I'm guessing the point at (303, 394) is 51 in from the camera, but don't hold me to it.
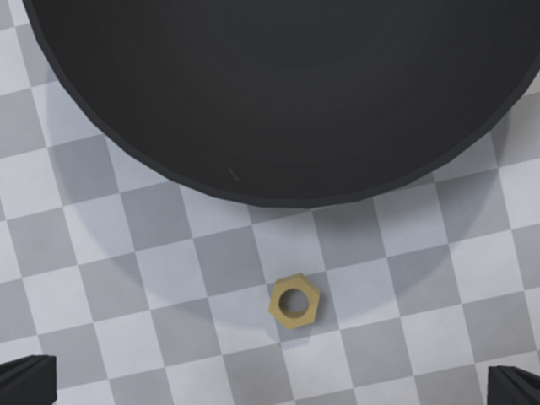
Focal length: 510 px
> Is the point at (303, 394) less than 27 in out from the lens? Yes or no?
yes
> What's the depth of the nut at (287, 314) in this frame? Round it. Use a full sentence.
The nut at (287, 314) is at a depth of 8 in.
